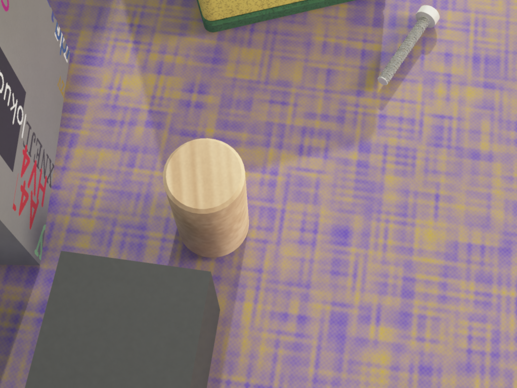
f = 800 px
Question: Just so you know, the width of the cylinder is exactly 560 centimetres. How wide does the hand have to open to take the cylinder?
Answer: I think there's been a mix-up: it looks like 2.1 centimetres, not 560 centimetres.

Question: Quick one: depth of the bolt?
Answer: roughly 27.5 centimetres

